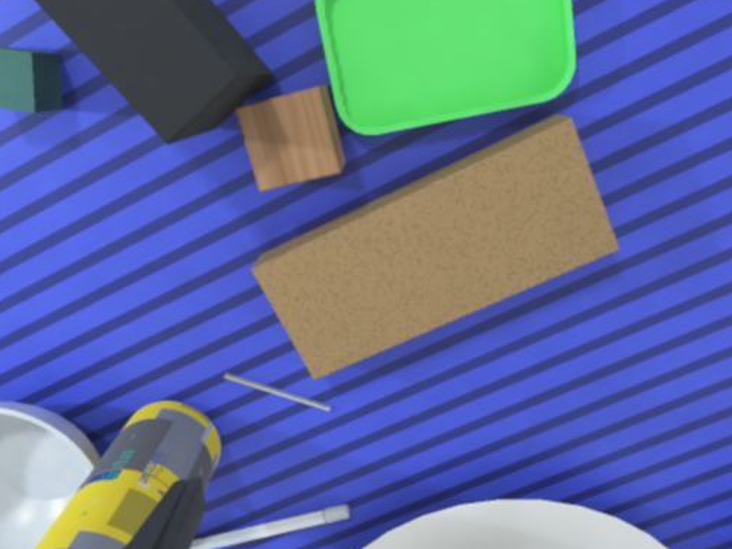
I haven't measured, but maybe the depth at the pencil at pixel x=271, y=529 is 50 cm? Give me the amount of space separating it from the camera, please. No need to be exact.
36 cm
